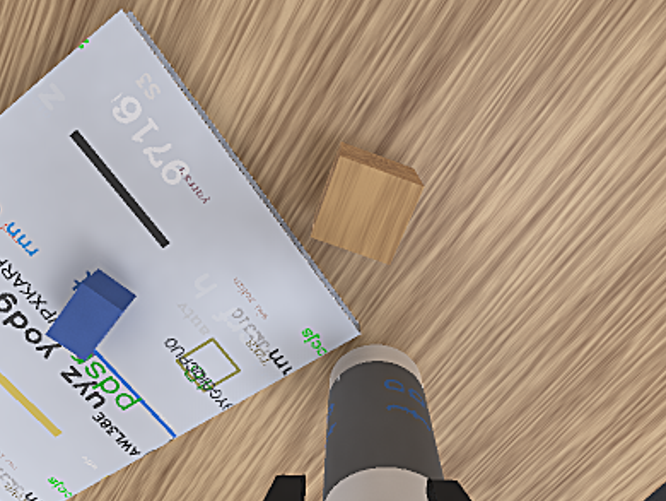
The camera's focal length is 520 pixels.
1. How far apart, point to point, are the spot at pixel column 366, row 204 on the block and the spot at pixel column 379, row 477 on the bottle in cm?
9.8 cm
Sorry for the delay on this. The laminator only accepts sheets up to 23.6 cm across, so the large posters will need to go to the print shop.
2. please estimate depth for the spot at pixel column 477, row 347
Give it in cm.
25.7 cm
